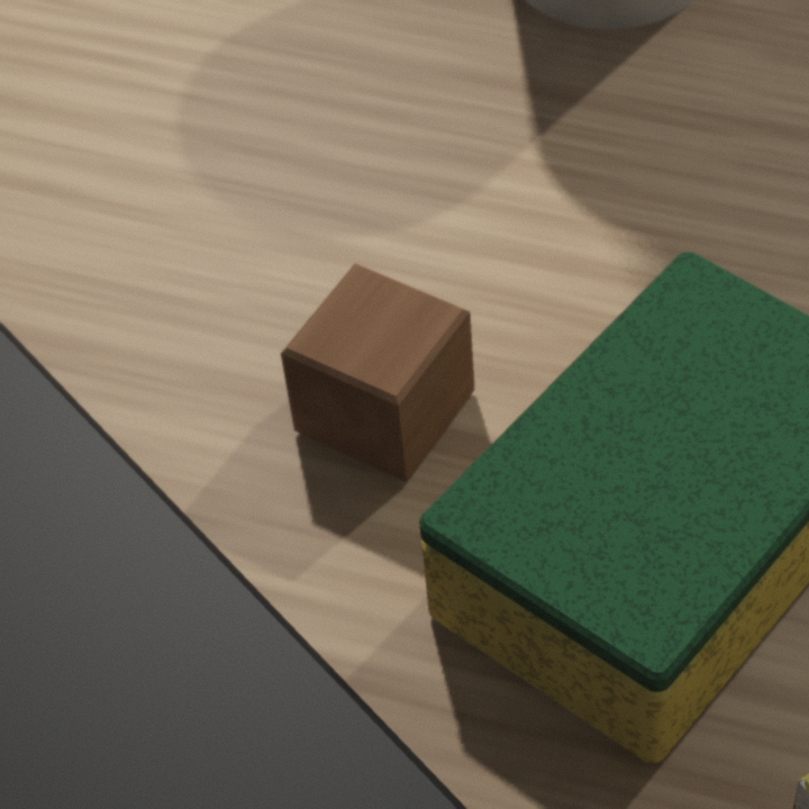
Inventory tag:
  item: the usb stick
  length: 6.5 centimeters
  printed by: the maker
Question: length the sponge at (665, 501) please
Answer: Approx. 9.1 centimeters.

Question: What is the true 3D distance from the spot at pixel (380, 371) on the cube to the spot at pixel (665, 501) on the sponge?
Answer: Approx. 6.6 centimeters.

